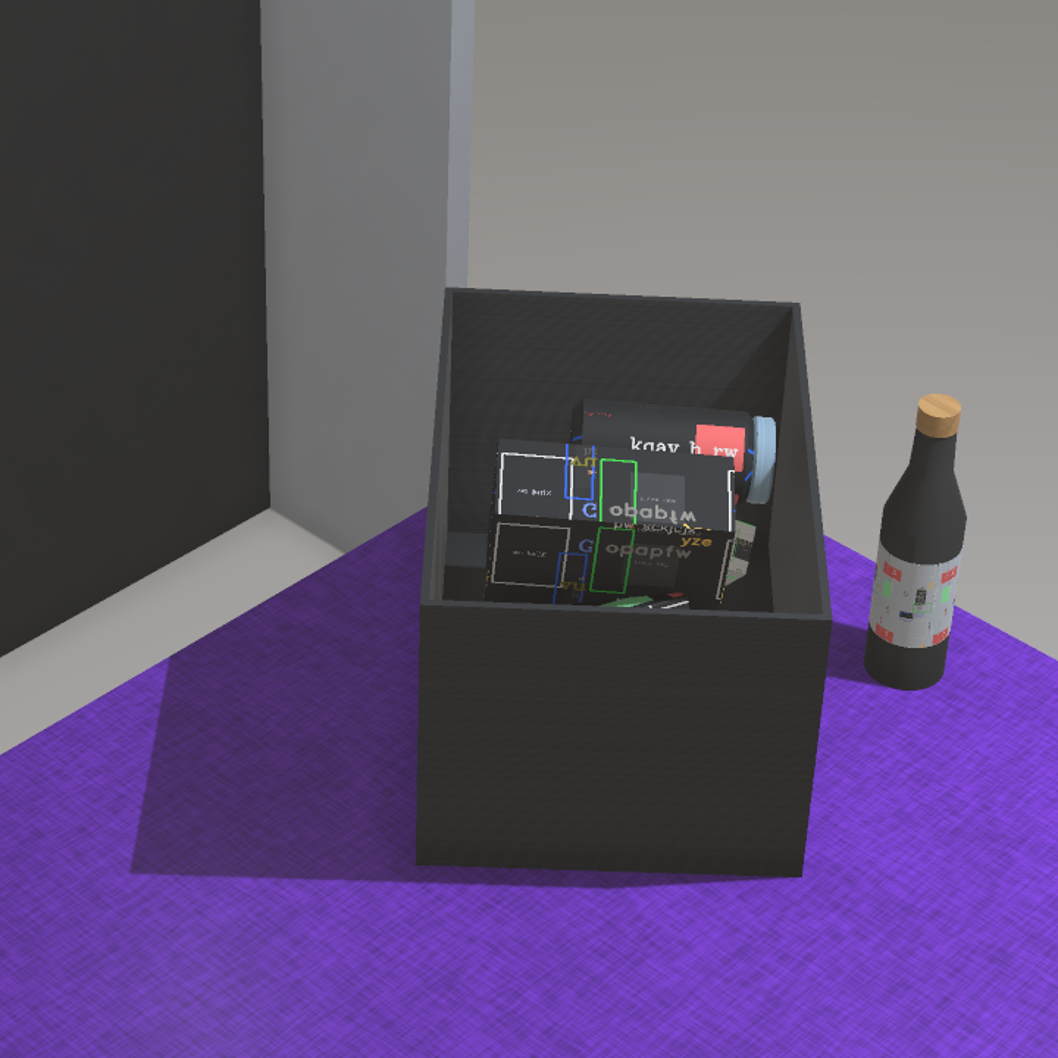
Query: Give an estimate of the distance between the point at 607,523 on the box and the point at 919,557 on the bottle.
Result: 0.9 feet
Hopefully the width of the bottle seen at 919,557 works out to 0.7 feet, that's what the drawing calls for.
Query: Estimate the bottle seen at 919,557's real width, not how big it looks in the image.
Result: 0.2 feet
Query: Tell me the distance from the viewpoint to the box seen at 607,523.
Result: 6.5 feet
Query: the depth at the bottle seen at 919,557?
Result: 7 feet
